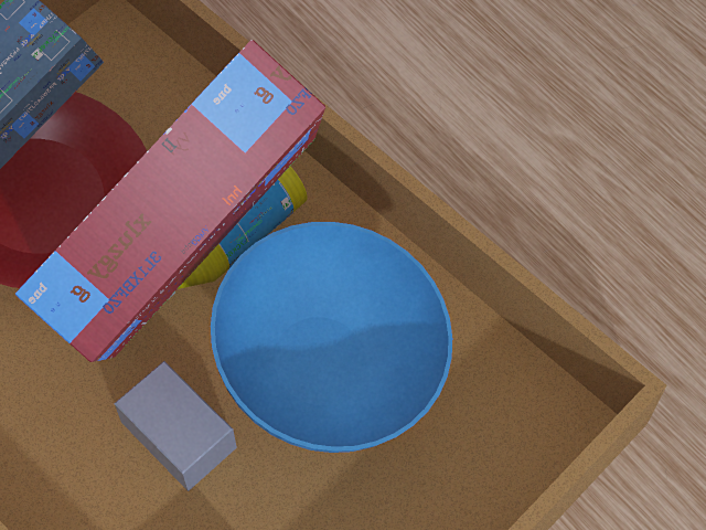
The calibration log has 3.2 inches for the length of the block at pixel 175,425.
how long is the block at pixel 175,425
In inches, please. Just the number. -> 3.2
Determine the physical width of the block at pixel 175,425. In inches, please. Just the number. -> 2.1
